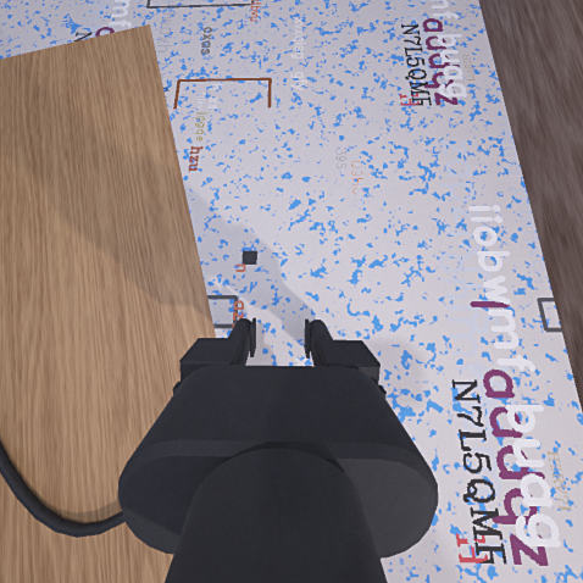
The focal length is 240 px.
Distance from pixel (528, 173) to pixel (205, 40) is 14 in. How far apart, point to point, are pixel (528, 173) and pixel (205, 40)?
14 in
